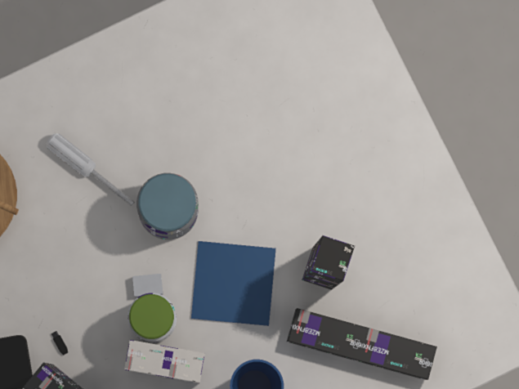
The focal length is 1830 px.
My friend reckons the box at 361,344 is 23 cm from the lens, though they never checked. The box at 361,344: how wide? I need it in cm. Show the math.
Distance ~ 236.7 cm
Edge pixels: (357, 360), (366, 327)
Span in the image = sqrt((366 - 357)**2 + (360 - 327)**2) = 34 px
Actual span = distance * span in the image / focal length = 236.7 * 34 / 1830 = 4.4 cm
